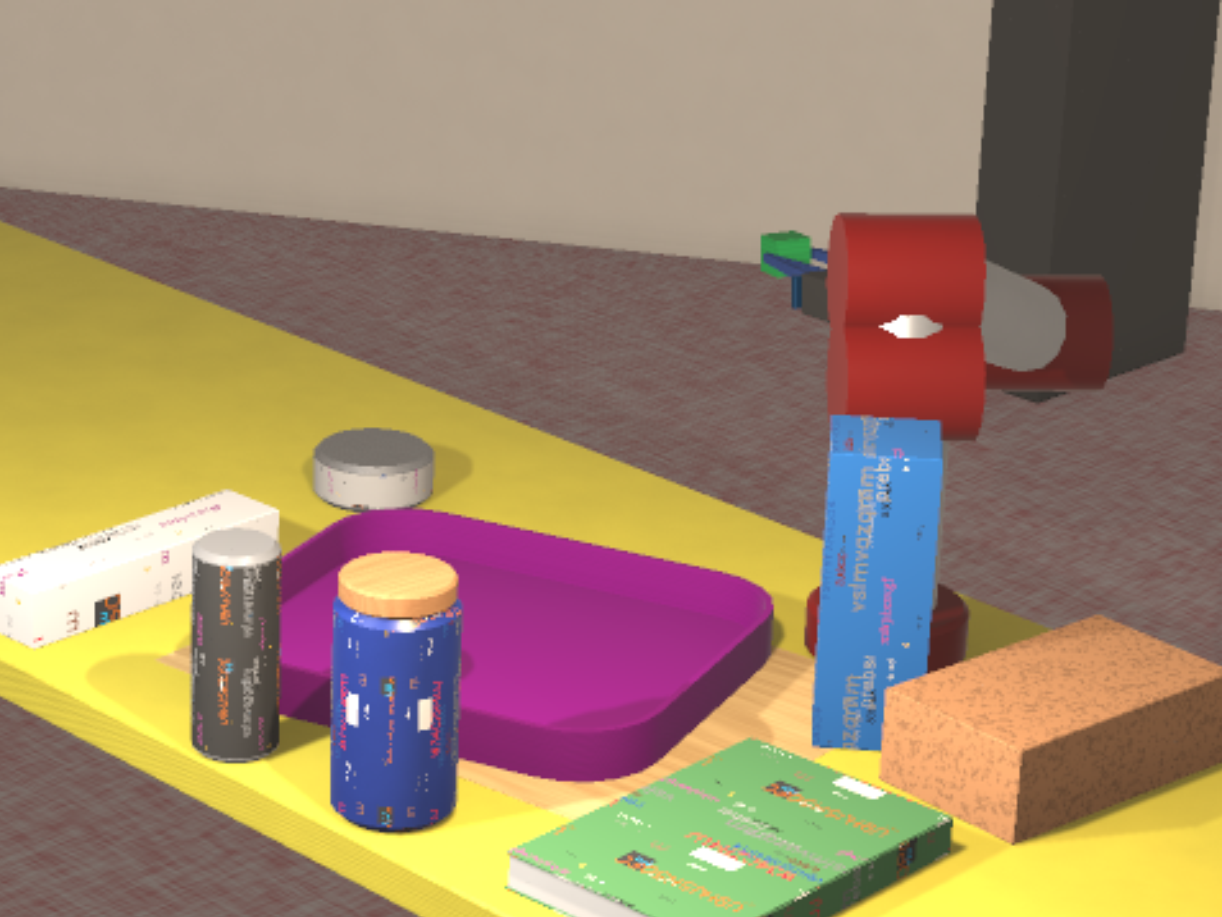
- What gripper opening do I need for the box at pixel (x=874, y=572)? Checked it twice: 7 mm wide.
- That 7 mm doesn't fit this picture. I'd estimate 7 centimeters.
